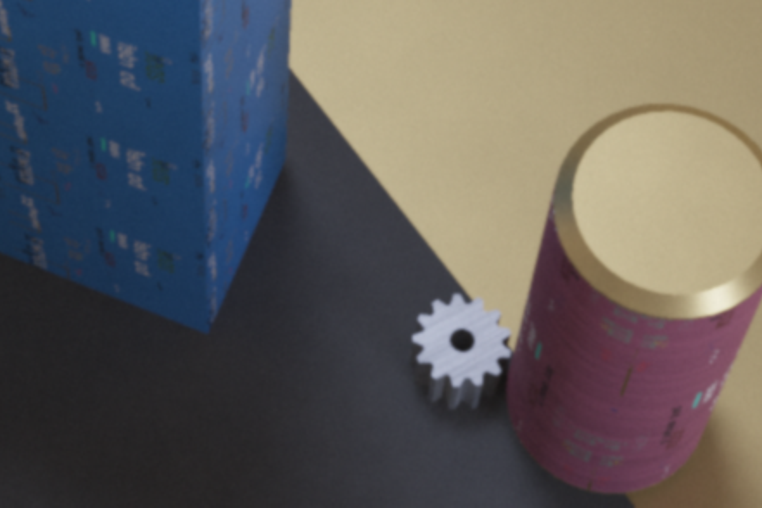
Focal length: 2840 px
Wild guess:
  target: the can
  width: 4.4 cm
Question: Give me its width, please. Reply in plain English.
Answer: Around 5.1 cm, I'd say.

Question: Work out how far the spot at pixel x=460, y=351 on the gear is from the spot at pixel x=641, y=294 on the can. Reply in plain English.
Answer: Just about 14 cm.

